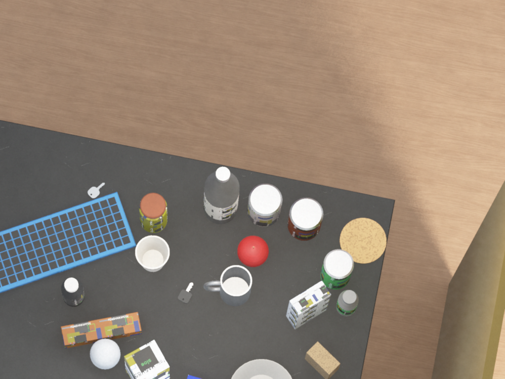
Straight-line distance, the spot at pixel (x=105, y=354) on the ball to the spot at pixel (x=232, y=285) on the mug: 33 centimeters.
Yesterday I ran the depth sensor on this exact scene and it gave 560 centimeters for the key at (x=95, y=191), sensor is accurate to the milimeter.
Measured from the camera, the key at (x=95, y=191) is 560 centimeters away.
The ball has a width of 7 centimeters.
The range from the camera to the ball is 543 centimeters.
